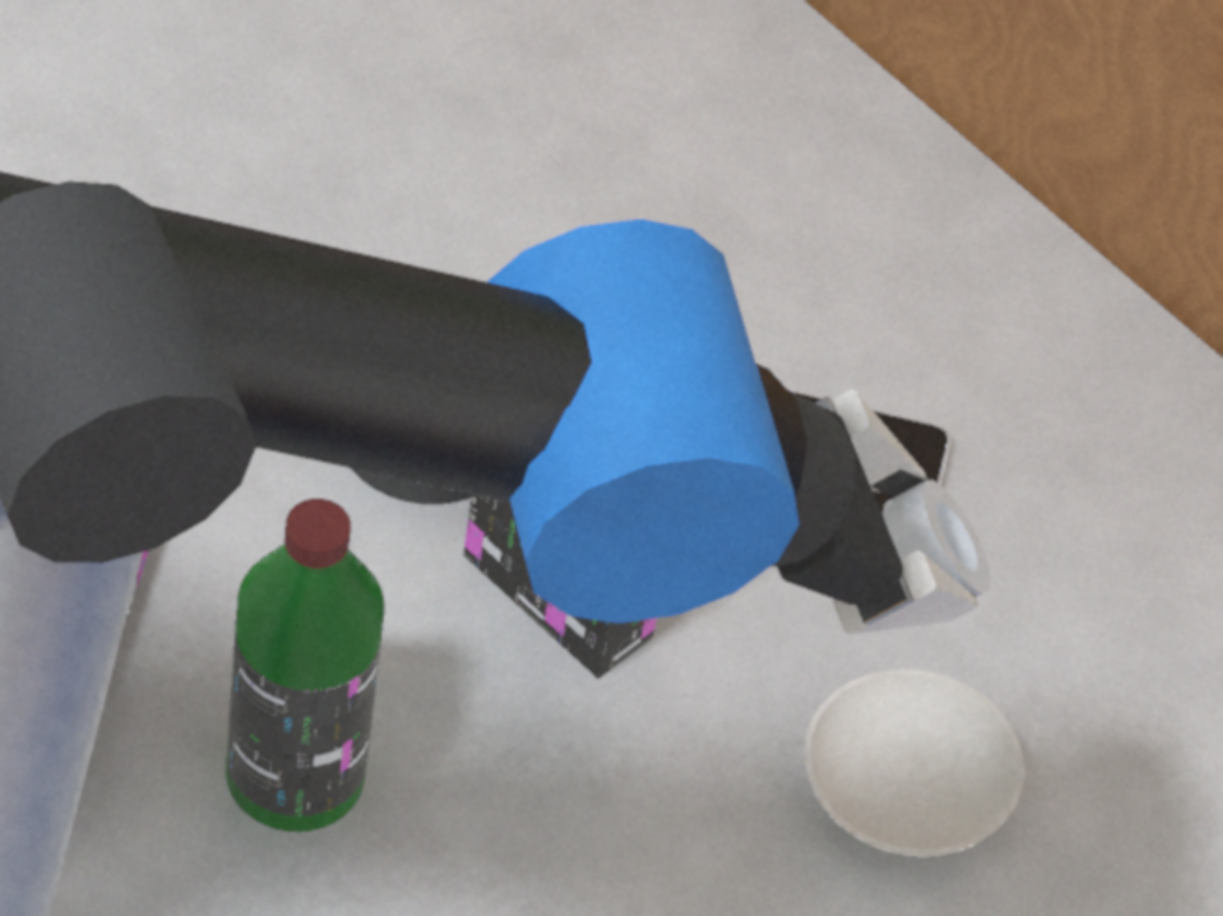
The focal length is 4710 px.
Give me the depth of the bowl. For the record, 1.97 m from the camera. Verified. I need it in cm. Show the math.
Distance from the camera = 197.0 cm (as stated)
There's nothing to calculate: the depth is 197.0 cm.
